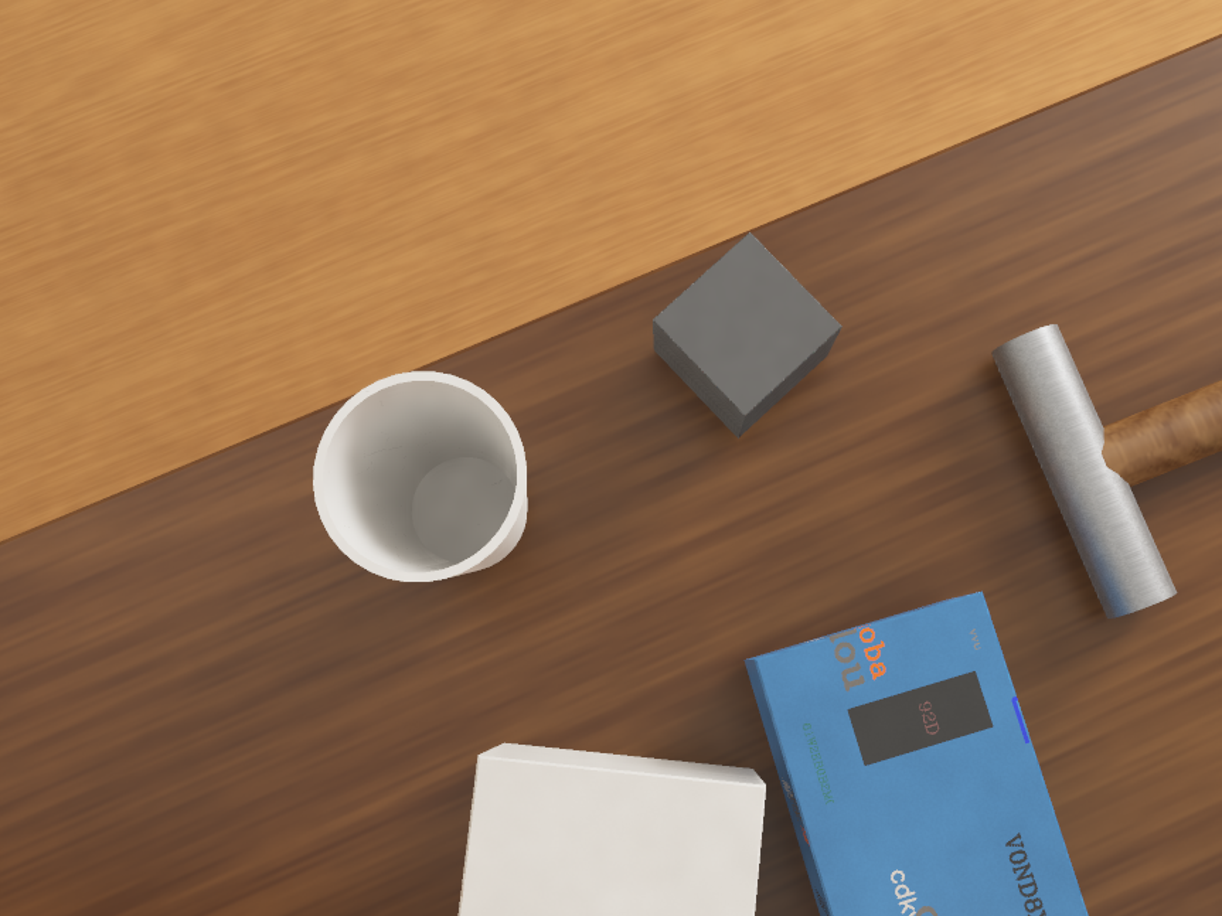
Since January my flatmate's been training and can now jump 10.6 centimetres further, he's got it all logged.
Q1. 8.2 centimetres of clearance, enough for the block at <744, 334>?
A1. Yes.

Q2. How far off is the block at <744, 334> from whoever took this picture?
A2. The block at <744, 334> has a depth from the camera of 49.1 centimetres.

